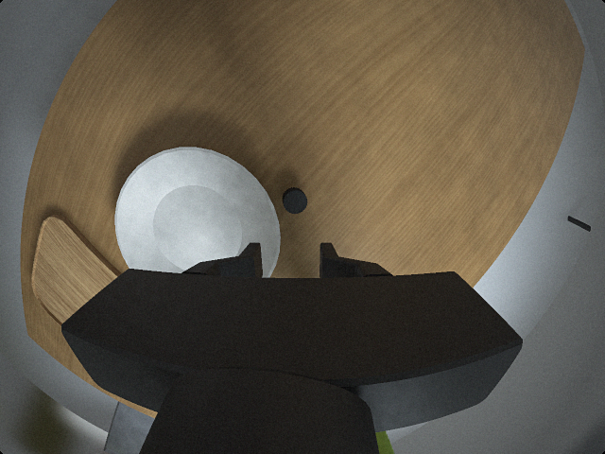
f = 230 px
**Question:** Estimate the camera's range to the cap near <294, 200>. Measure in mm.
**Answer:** Roughly 223 millimetres.

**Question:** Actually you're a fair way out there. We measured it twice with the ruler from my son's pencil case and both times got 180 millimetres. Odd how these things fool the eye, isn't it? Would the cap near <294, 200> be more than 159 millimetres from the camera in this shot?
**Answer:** Yes.

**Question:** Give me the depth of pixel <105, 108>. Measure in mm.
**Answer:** Roughly 132 millimetres.

